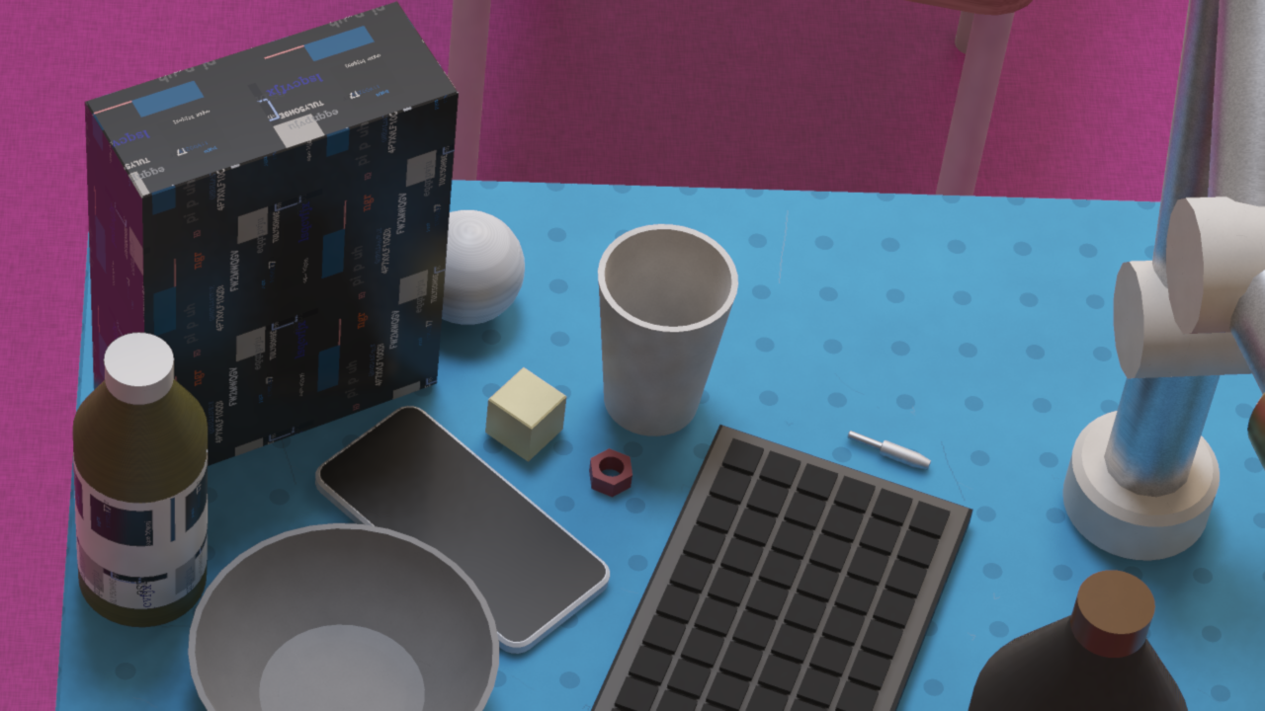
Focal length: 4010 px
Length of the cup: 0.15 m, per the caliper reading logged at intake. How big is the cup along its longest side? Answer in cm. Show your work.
True size = 15.0 cm (as stated)
Answer: 15.0 cm
